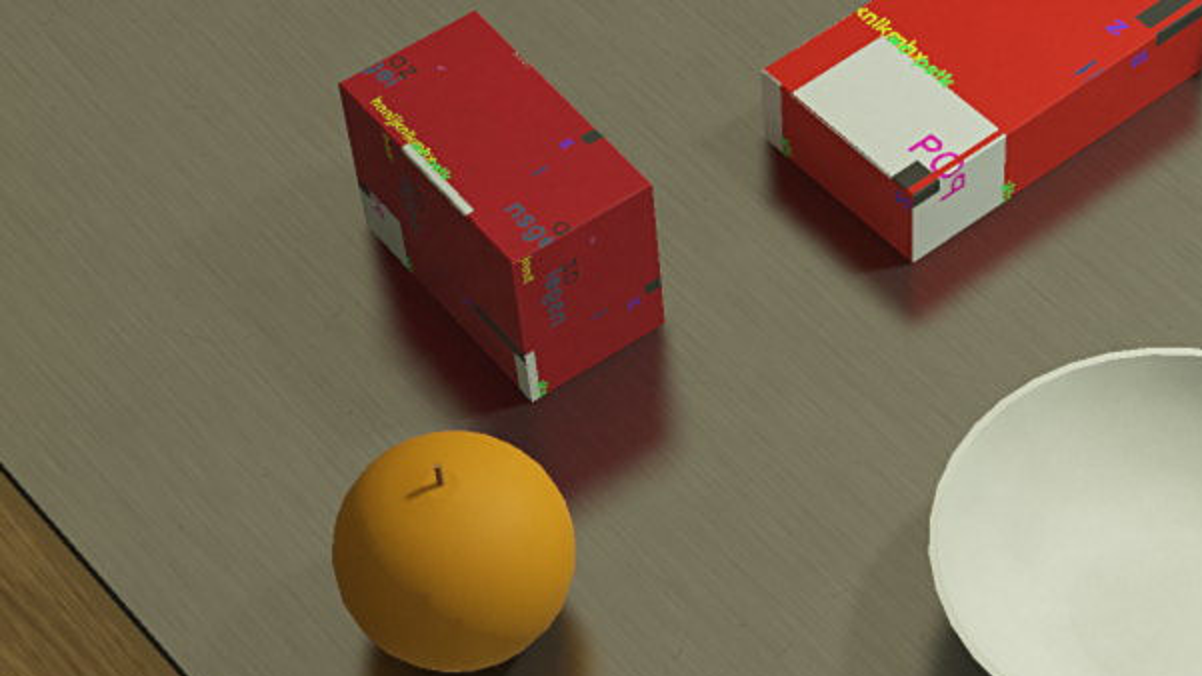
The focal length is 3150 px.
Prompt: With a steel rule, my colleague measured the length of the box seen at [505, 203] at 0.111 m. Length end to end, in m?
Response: 0.111 m

